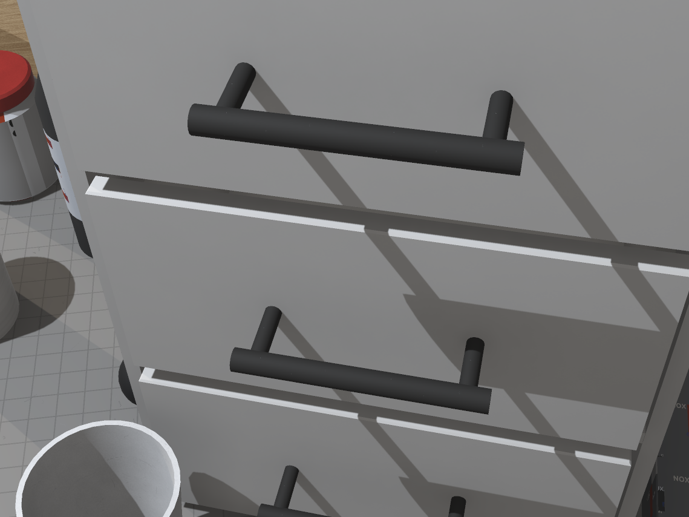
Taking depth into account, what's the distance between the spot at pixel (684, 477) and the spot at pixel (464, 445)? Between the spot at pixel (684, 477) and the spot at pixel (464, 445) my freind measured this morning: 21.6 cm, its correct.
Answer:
21.6 cm
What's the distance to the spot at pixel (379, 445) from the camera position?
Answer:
72 cm
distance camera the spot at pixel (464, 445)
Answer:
69.7 cm
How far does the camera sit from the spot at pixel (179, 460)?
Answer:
79.9 cm
